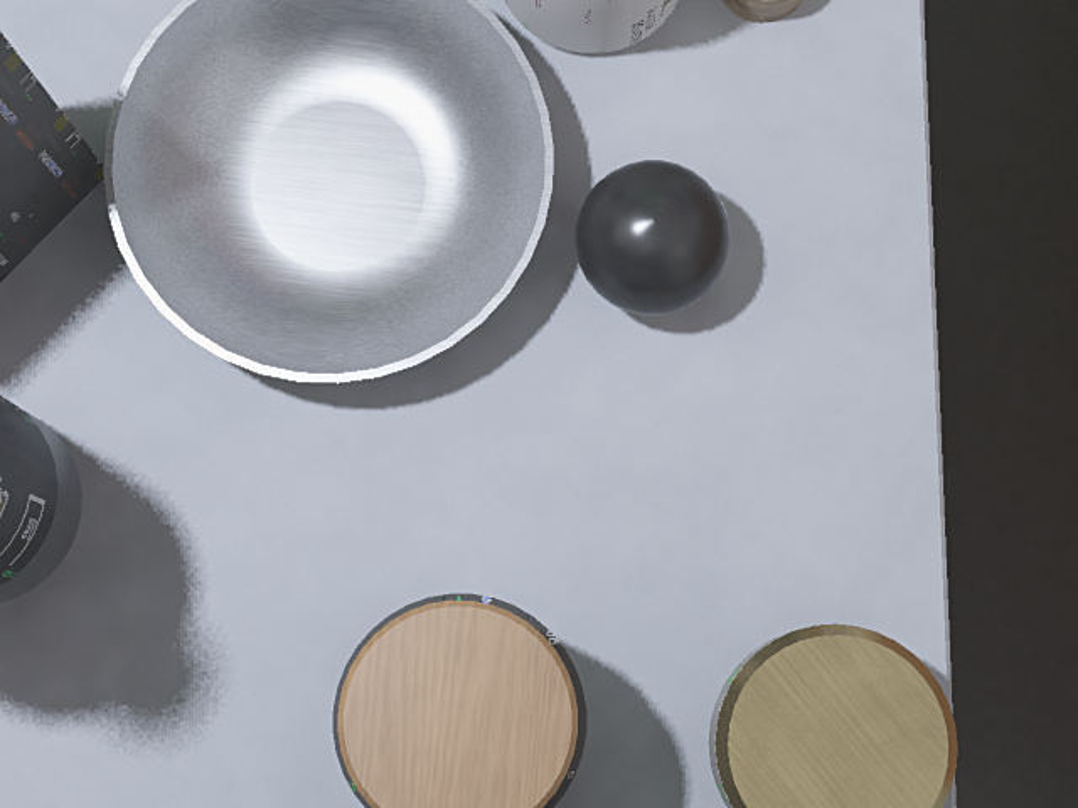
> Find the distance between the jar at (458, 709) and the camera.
Approximately 0.648 m.
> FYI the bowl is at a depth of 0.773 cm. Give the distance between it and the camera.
It looks closer to 0.773 m, so I'd double-check that 0.773 cm.
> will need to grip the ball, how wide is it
Roughly 0.056 m.
